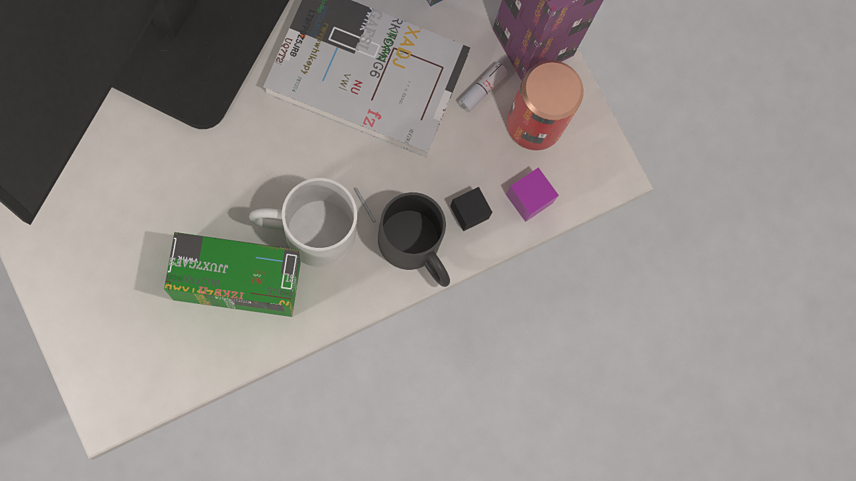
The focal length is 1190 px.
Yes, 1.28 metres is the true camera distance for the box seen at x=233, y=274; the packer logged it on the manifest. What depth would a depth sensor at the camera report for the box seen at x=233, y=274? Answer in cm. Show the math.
Depth = 128.0 cm (given)
No estimate is needed, so the answer is 128.0 cm.
